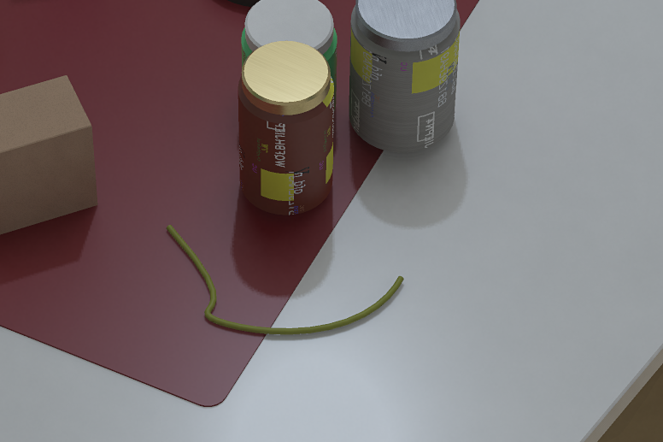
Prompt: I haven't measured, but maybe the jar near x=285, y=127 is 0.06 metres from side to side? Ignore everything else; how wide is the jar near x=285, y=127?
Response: 0.08 metres

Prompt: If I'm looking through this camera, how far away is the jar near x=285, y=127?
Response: 2.38 metres

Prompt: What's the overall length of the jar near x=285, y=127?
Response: 0.15 metres

